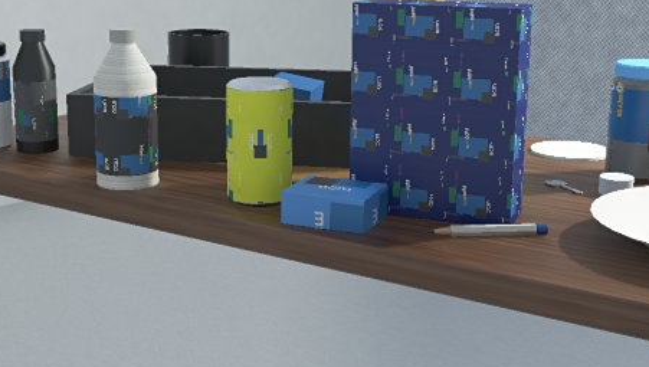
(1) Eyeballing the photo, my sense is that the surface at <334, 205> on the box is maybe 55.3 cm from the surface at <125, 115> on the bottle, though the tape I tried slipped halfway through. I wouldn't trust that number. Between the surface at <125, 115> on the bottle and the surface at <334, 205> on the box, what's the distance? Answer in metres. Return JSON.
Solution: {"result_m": 0.262}
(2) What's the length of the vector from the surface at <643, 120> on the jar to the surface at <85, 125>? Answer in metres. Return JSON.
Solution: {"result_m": 0.634}
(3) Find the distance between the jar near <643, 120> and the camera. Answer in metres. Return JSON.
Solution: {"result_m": 1.141}
